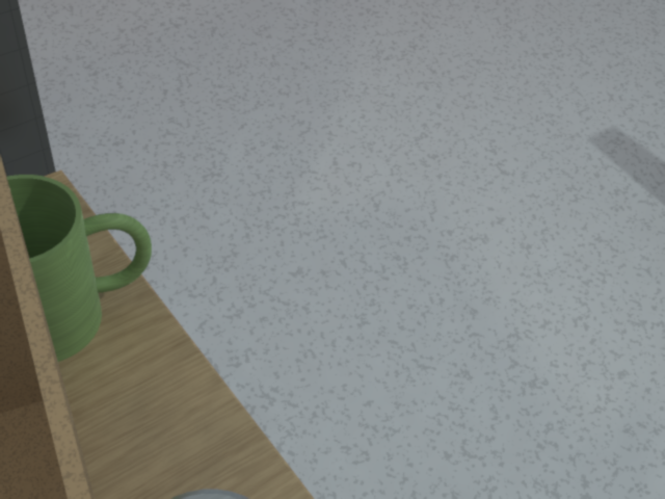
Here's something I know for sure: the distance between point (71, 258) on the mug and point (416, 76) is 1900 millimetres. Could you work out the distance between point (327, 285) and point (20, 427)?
It comes to 1324 millimetres.
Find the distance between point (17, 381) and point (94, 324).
67 millimetres
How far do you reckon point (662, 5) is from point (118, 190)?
Straight line: 1663 millimetres.
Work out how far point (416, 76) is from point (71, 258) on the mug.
It's 1900 millimetres.
